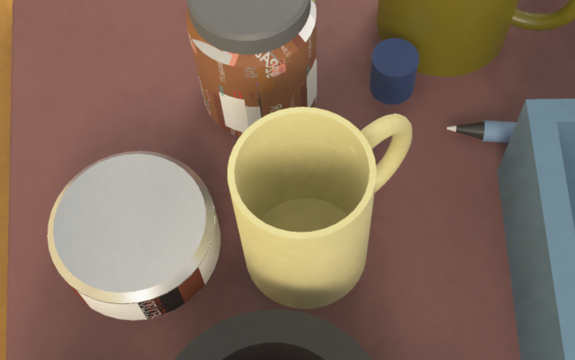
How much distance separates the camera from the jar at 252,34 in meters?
Roughly 0.396 m.
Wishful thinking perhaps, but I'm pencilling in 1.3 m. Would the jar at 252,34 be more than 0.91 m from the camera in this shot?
No.
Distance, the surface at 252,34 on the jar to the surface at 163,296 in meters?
Roughly 0.135 m.
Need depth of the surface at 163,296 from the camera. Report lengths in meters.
Roughly 0.41 m.
